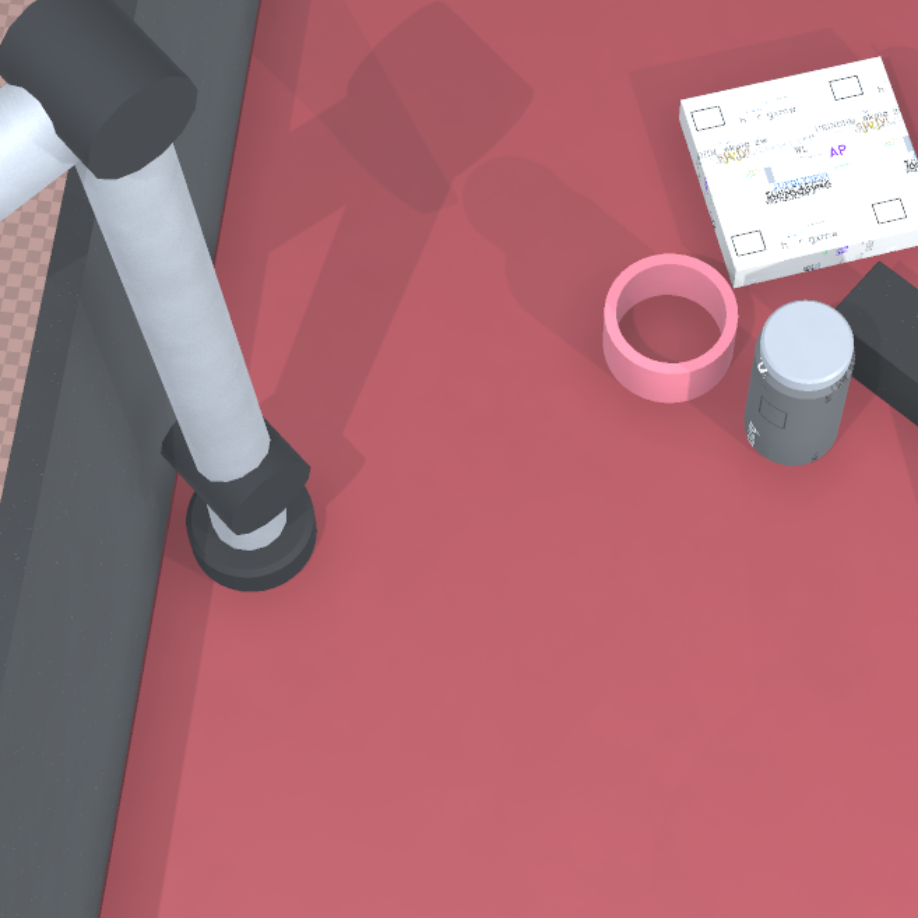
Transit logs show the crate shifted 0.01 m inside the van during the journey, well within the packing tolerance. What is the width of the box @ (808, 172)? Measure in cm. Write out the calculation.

Distance ≈ 201.0 cm
Edge pixels: (704, 195), (912, 146)
Apparent size = √((912 − 704)² + (195 − 146)²) = 214 px
Focal length ≈ 2820 px
Real size = distance × apparent size ÷ focal length = 201.0 × 214 ÷ 2820 = 15.3 cm
